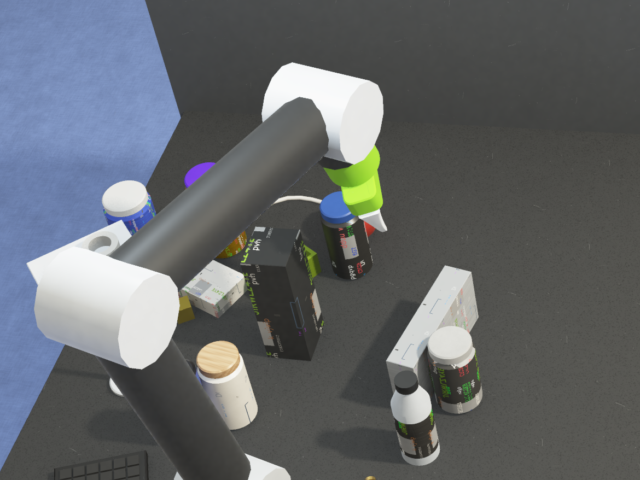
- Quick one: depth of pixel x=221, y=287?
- approx. 2.44 meters
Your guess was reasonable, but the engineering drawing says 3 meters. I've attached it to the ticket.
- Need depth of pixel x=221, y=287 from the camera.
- 3 meters
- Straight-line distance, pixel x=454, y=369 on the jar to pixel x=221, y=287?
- approx. 0.54 meters
